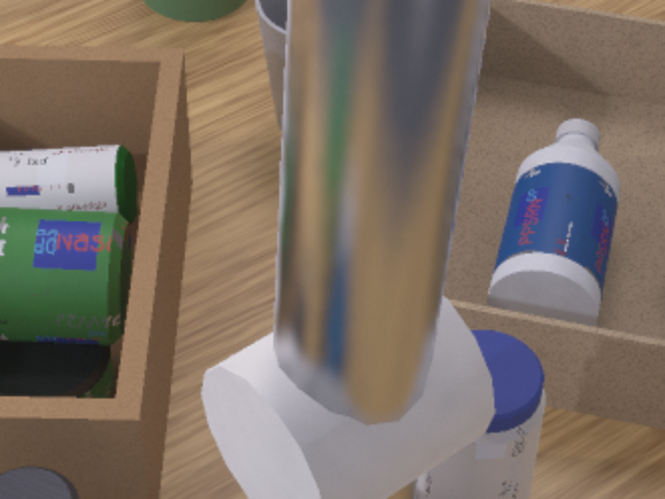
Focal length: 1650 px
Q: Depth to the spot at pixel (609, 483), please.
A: 97.6 cm
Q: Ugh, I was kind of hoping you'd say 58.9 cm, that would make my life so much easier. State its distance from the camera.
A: 97.6 cm
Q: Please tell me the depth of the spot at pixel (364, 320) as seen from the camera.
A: 68.5 cm
